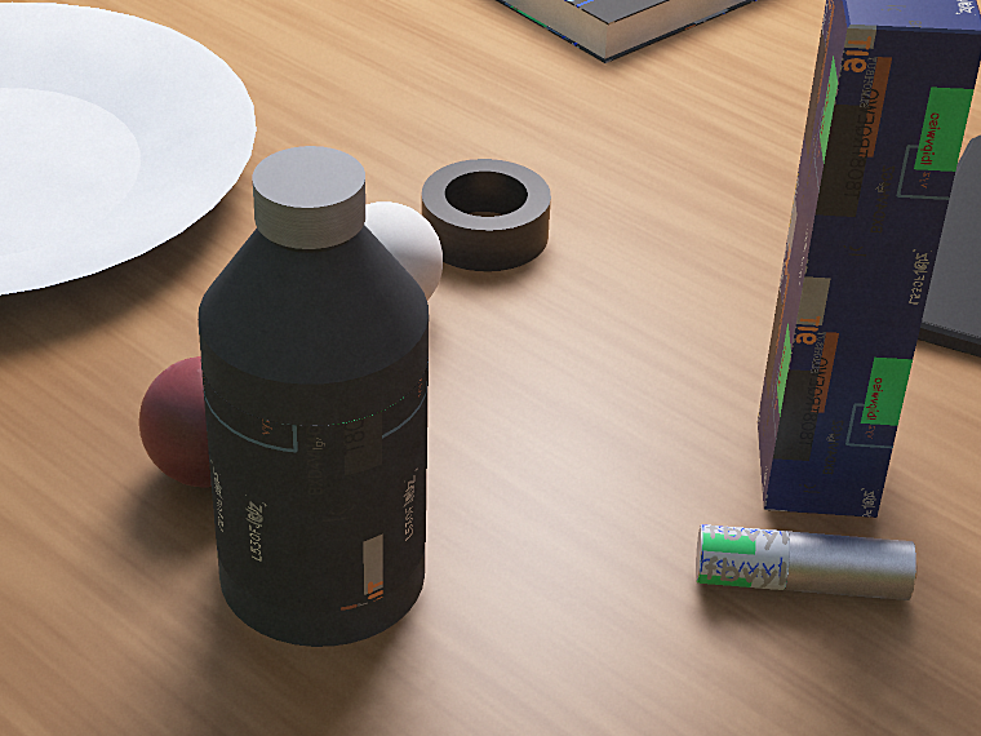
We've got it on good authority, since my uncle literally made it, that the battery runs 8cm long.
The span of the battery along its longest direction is 8cm.
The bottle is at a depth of 60.7cm.
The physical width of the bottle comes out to 7.5cm.
